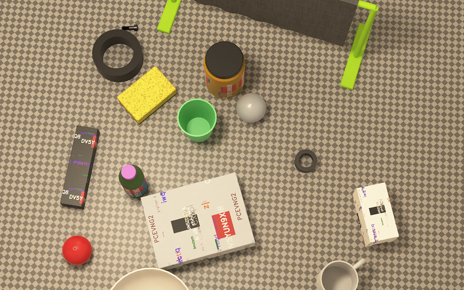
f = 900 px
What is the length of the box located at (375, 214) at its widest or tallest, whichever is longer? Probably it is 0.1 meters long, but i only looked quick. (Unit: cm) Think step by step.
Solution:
Depth ≈ 193.2 cm
Edge pixels: (368, 186), (382, 243)
Size in pixels = √((382 - 368)² + (243 - 186)²) = 59 px
Physical size = depth · size in pixels / focal length = 193.2 · 59 / 900 = 12.7 cm
